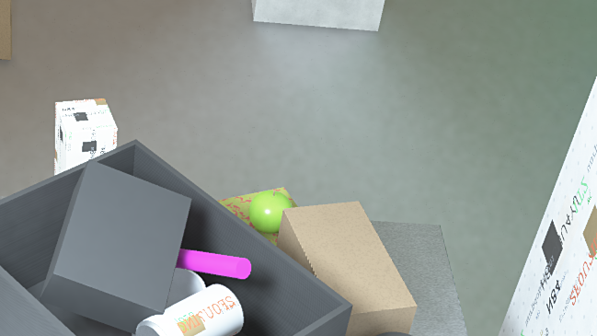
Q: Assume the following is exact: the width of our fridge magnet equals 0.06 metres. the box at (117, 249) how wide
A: About 0.14 metres.
